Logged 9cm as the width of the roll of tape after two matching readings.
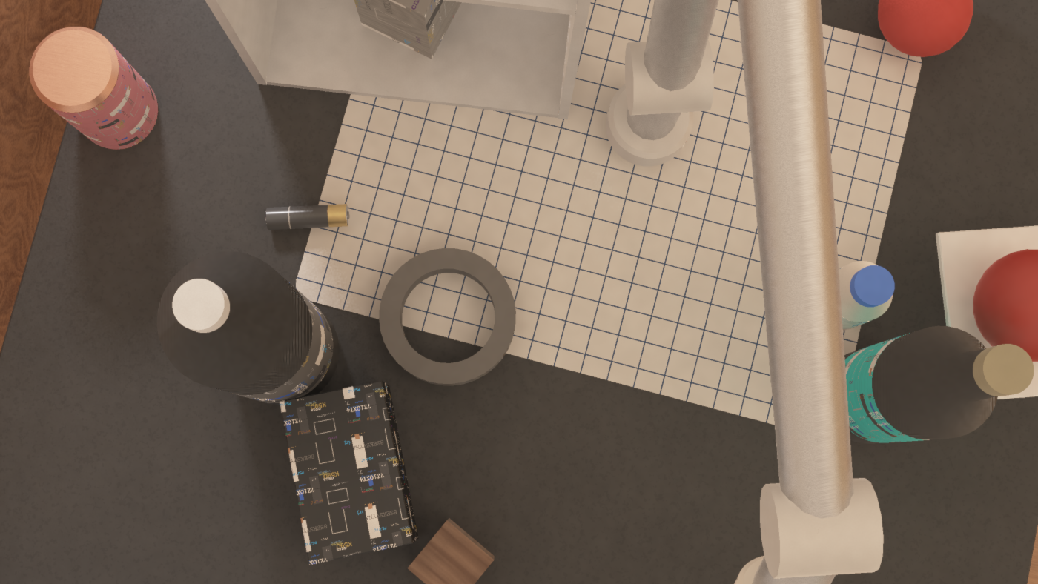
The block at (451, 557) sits 83cm from the camera.
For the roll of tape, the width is 9cm.
